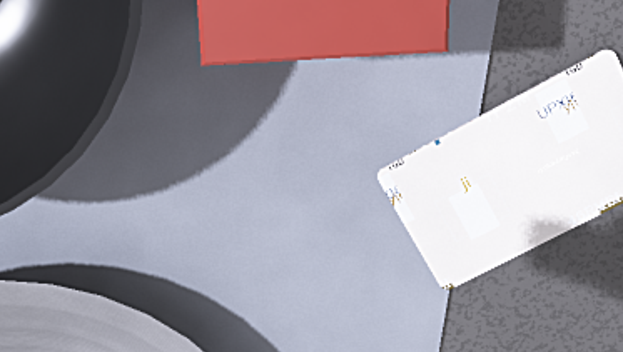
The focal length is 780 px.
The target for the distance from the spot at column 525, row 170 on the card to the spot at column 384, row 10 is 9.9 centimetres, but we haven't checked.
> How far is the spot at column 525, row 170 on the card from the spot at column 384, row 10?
~11 centimetres
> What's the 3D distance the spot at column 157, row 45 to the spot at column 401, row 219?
~10.3 centimetres
